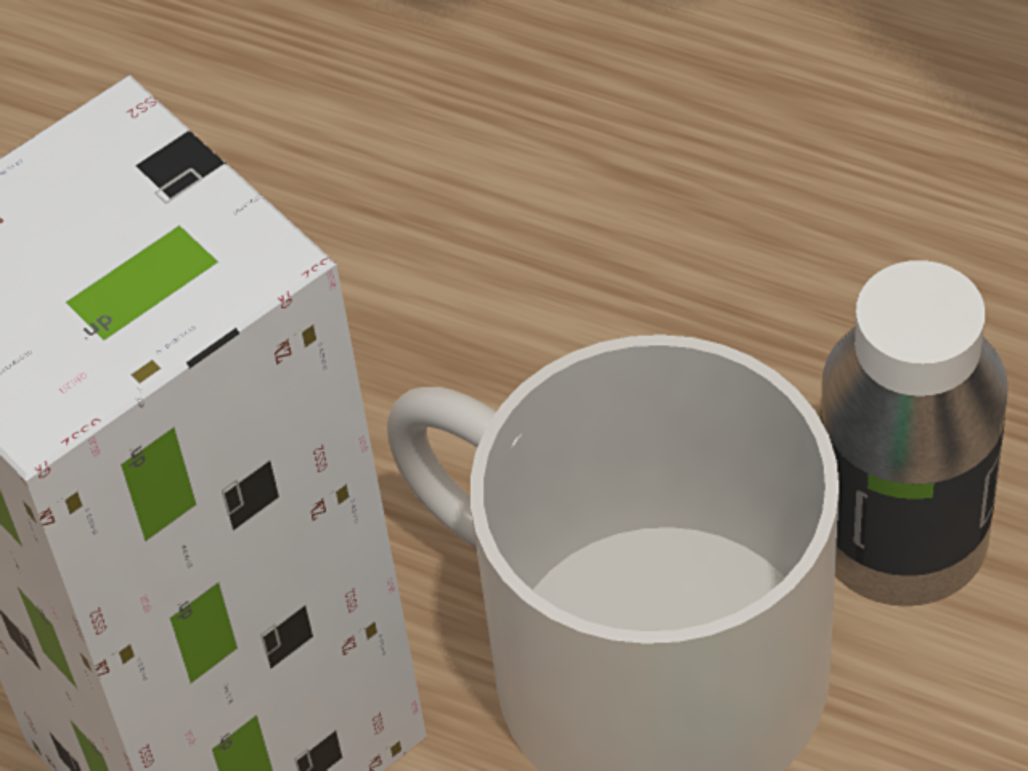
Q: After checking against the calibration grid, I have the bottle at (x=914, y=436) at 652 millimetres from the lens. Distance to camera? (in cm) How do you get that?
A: Distance from the camera = 65.2 cm (your figure)
There's nothing to calculate: the depth is 65.2 cm.
